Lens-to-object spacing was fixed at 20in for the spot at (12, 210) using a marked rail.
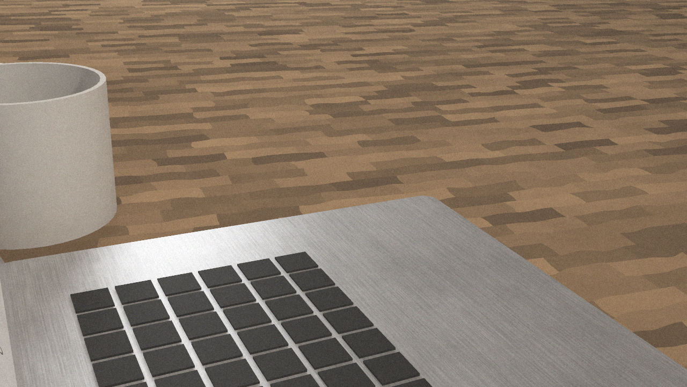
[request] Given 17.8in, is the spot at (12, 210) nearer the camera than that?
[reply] nope
